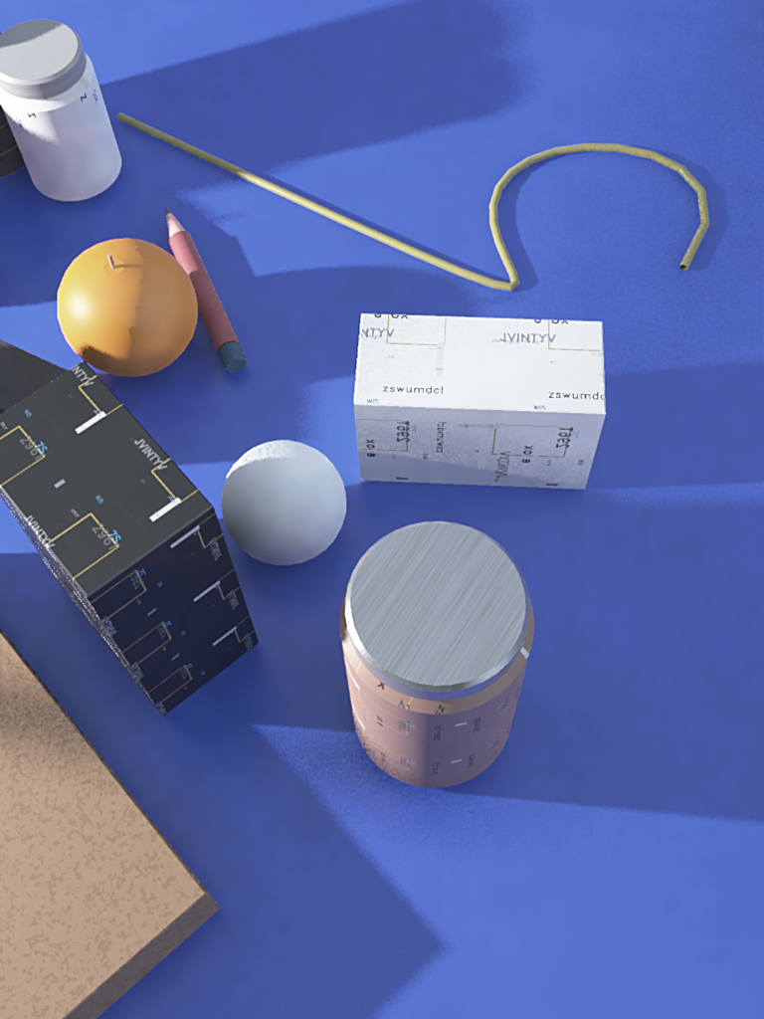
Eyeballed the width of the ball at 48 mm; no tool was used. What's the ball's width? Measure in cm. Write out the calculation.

Distance ≈ 59.6 cm
Opposite edges: (240, 459), (328, 547)
Size in the image = sqrt((328 - 240)^2 + (547 - 459)^2) = 124 px
Focal length ≈ 1140 px
Physical size = distance * size in the image / focal length = 59.6 * 124 / 1140 = 6.5 cm
